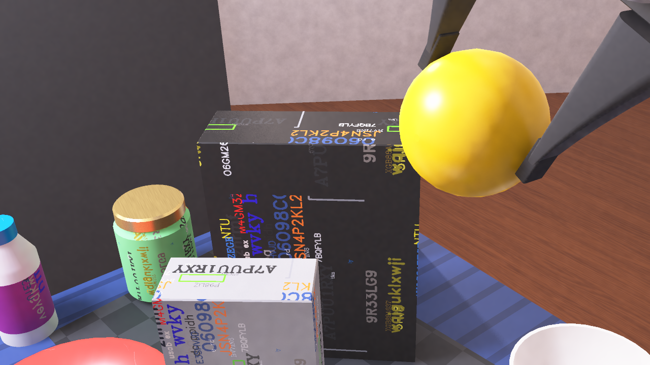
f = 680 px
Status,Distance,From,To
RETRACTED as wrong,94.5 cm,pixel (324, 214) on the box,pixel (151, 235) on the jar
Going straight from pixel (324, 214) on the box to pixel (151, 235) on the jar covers 19 cm.
